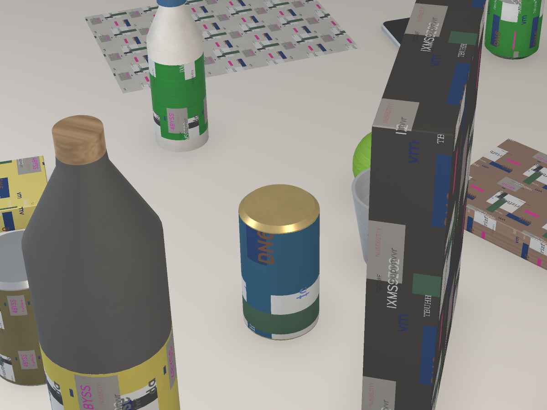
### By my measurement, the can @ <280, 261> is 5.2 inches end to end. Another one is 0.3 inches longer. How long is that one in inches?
5.5 inches.

